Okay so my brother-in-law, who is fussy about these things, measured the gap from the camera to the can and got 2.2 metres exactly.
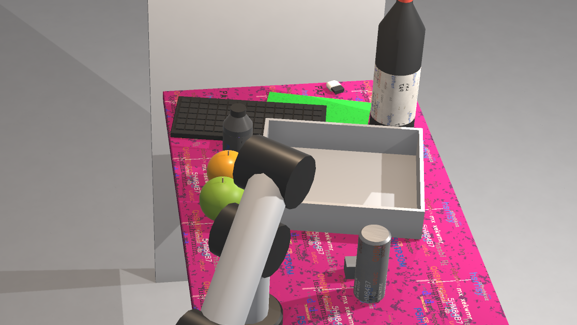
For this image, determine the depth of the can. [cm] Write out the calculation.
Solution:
Distance = 220.0 cm (as stated)
There's nothing to calculate: the depth is 220.0 cm.
